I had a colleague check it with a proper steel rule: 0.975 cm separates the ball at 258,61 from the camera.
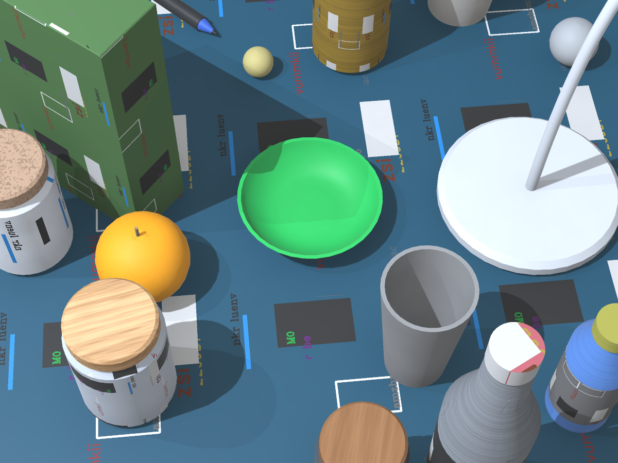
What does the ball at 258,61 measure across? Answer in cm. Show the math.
0.975 cm can't be right, so I'll go by the picture.
Depth ≈ 97.5 cm
Edges: (242, 61), (273, 61)
Size in the image = 273 - 242 = 31 px
Focal length ≈ 1120 px
Real size = depth · size in the image / focal length = 97.5 · 31 / 1120 = 2.7 cm
